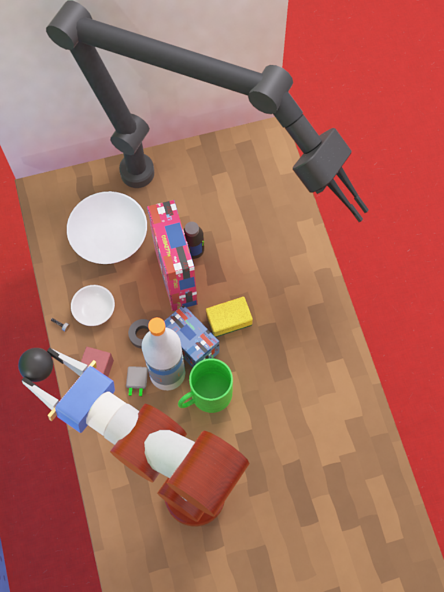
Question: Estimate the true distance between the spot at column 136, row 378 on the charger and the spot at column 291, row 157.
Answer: 2.1 ft.

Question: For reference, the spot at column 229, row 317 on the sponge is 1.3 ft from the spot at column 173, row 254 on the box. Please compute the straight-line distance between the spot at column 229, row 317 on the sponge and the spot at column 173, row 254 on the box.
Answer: 1.3 ft.

